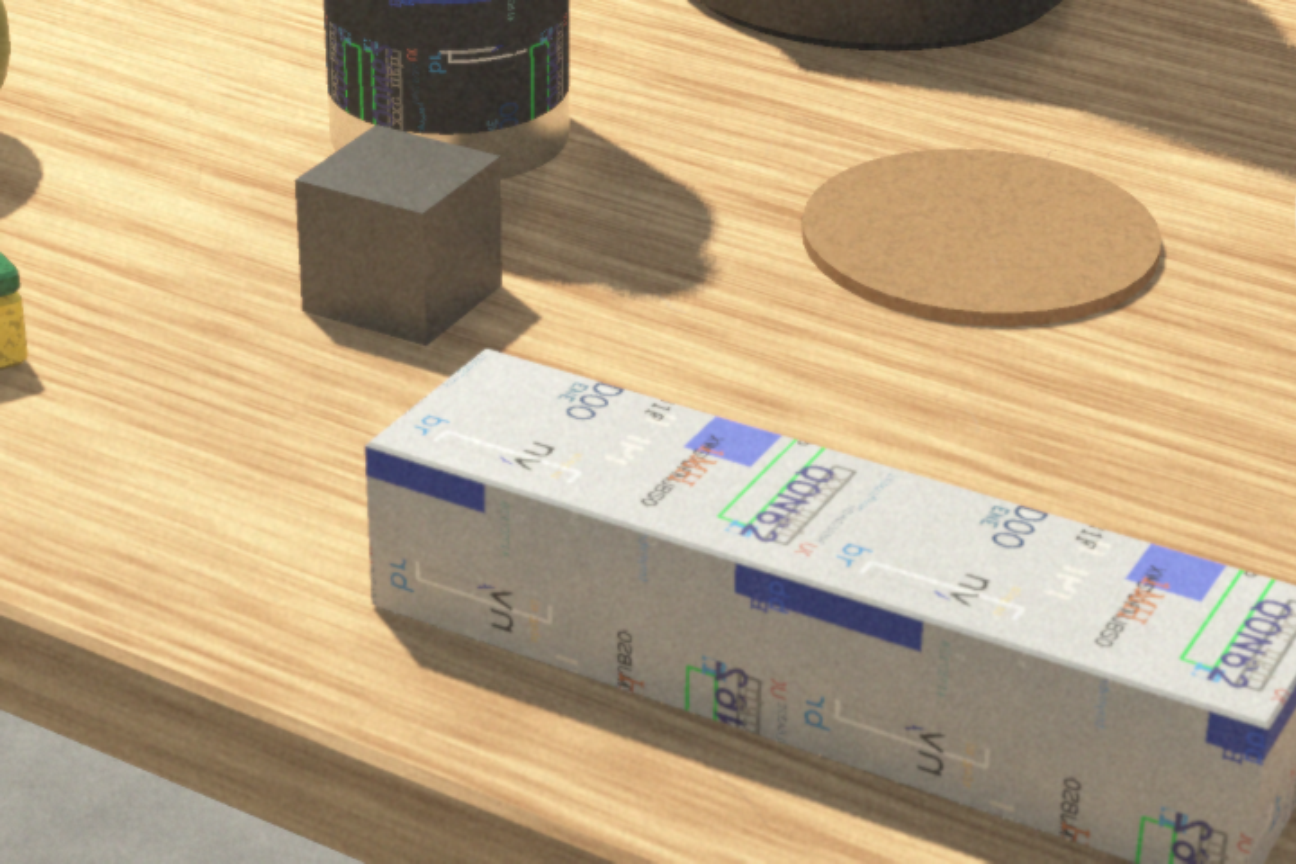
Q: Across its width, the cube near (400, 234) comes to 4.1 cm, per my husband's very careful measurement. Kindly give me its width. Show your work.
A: True size = 4.1 cm (given)
Answer: 4.1 cm
